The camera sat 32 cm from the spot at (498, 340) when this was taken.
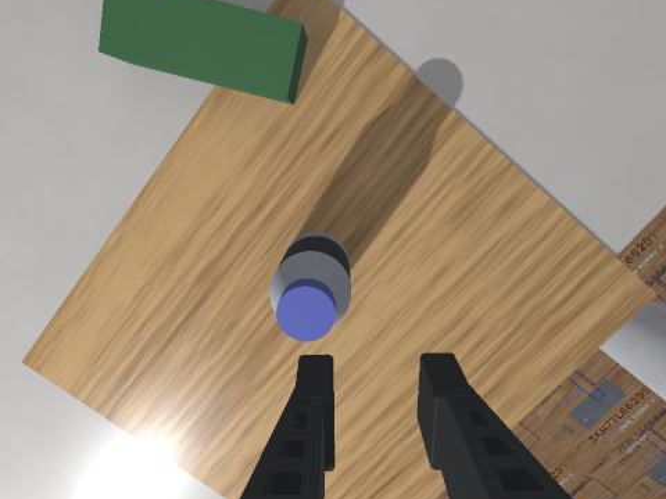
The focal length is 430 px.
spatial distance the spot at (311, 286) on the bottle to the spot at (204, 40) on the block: 15 cm
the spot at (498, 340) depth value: 32 cm
